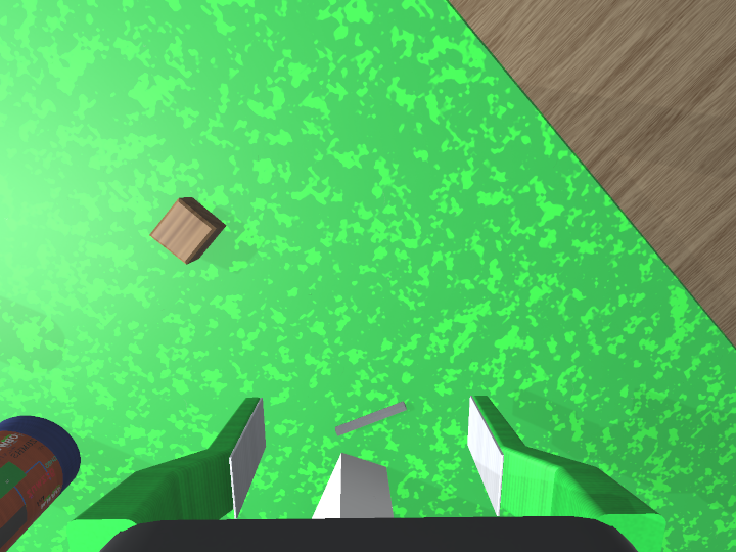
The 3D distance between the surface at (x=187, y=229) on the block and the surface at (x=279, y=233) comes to 5 cm.
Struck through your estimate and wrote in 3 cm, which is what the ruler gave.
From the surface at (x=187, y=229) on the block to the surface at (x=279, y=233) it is 3 cm.
